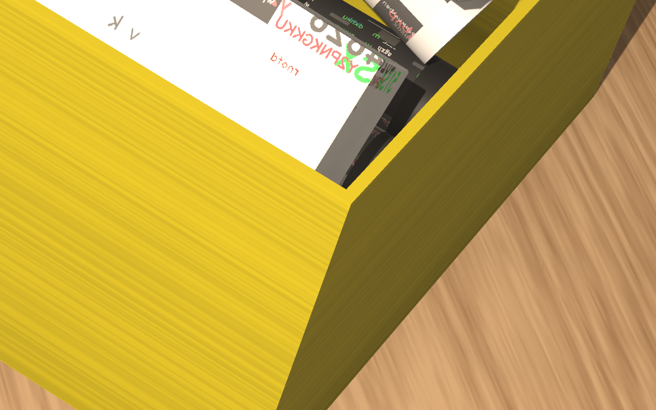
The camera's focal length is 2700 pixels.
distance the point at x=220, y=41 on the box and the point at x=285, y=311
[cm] 15.1
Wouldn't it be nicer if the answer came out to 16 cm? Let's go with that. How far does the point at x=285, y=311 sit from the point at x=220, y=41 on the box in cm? 15.1
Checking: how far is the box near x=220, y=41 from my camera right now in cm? 128.5
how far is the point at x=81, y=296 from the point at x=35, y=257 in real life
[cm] 2.8
